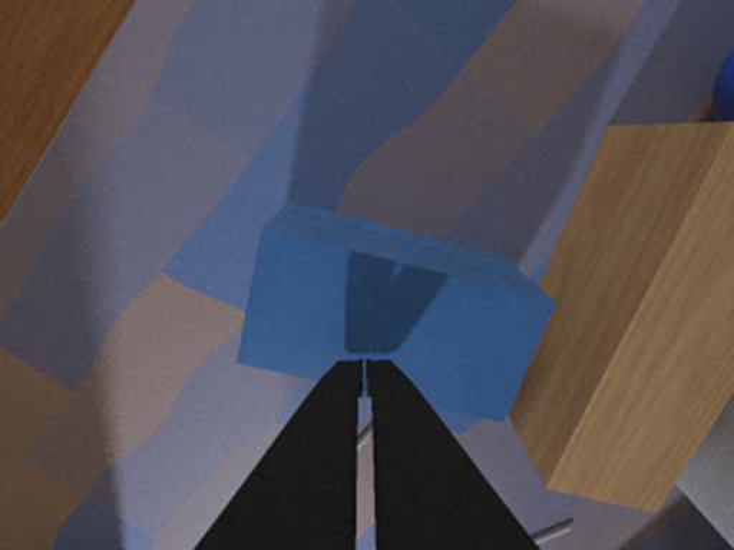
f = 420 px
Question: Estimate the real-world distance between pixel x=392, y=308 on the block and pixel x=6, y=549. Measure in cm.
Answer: 30.8 cm

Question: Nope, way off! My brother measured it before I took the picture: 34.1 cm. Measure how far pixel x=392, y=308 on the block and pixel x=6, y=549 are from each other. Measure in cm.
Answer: 34.1 cm

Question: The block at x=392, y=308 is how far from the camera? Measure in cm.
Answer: 17 cm

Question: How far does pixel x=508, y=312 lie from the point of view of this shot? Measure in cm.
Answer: 17.2 cm

